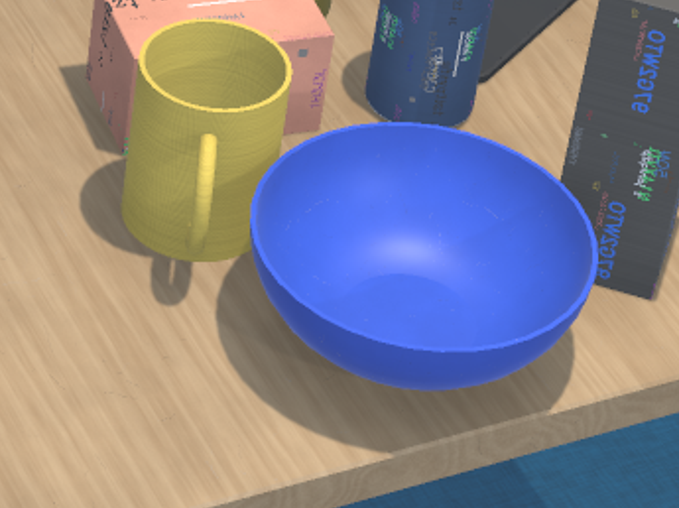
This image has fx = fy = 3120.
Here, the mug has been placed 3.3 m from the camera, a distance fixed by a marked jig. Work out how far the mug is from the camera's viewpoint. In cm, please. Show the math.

Distance from the camera = 330.0 cm (from the question)
There's nothing to calculate: the depth is 330.0 cm.
